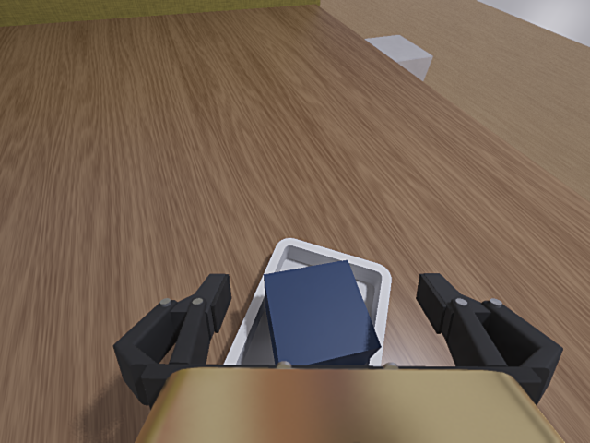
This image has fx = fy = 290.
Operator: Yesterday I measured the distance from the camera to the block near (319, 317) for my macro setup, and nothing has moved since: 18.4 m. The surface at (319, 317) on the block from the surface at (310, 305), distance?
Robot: approximately 1 cm
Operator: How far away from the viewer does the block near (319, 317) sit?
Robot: It looks closer to 18.4 cm, so I'd double-check that 18.4 m.
